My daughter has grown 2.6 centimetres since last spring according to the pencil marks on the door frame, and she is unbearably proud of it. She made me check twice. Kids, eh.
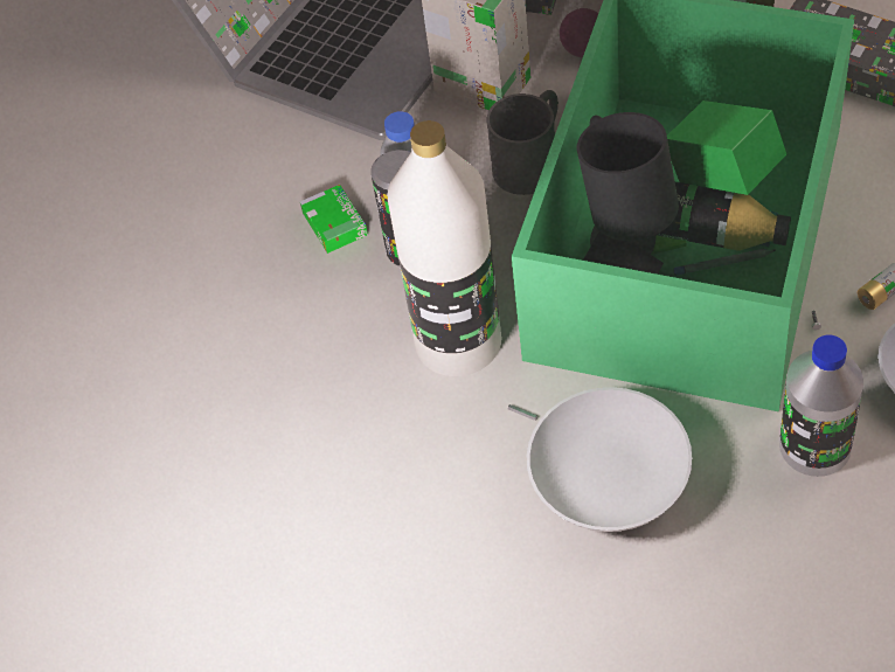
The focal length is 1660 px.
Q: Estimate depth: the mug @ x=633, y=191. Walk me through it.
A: Real span ≈ 8.3 cm
Endpoints: (585, 183), (671, 168)
Apparent span = √((671 - 585)² + (183 - 168)²) = 87 px
Distance = focal length × real span / apparent span = 1660 × 8.3 / 87 = 158.4 cm
